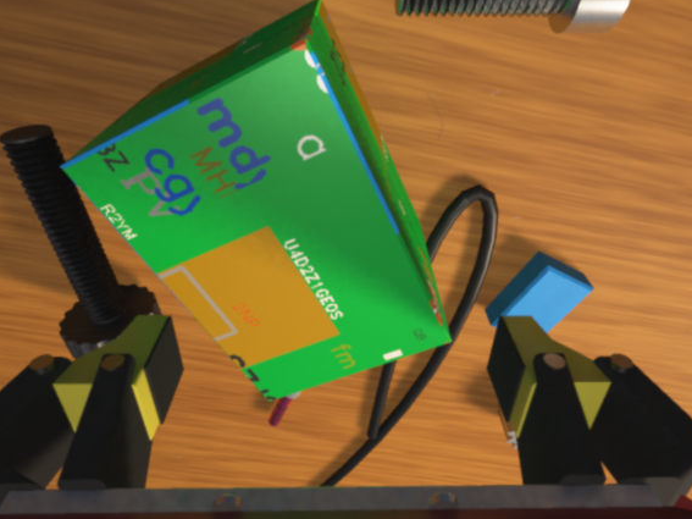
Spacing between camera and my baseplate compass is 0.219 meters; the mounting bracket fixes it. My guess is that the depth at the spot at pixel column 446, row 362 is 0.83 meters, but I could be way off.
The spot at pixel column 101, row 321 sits 0.191 meters from the camera.
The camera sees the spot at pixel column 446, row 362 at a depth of 0.244 meters.
